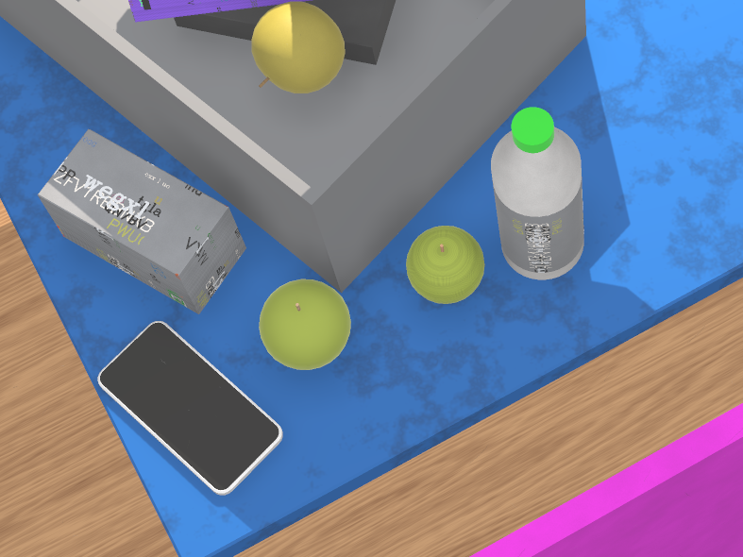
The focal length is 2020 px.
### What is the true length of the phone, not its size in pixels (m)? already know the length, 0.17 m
0.17 m.

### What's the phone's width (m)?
0.08 m.

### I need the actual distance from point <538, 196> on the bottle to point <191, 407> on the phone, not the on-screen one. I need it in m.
0.39 m.

